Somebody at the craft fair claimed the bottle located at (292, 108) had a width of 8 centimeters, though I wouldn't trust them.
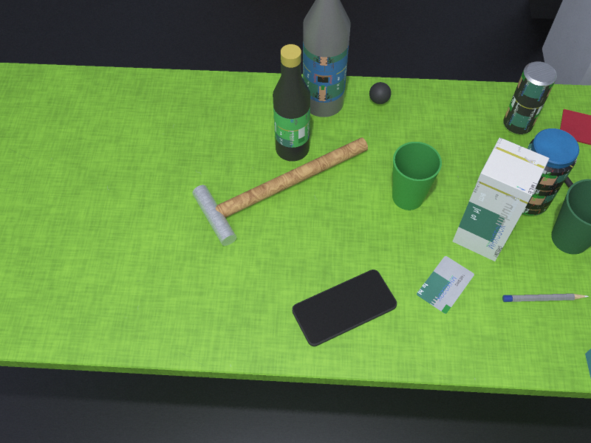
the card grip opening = 5 centimeters
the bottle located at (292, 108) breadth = 6 centimeters
